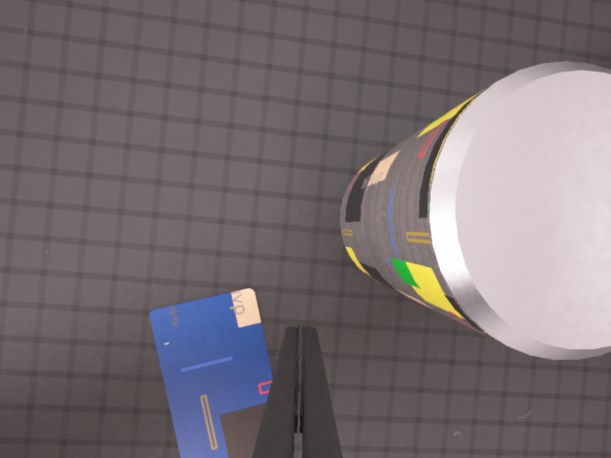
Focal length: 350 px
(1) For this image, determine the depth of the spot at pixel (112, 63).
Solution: 17.4 cm
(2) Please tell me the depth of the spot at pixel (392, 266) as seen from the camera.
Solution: 11.8 cm
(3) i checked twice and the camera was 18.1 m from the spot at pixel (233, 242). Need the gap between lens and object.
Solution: 18.1 m can't be right. It looks like about 18.1 cm.
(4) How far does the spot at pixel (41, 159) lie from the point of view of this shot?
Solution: 17.1 cm
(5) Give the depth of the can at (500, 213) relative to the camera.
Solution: 7.9 cm
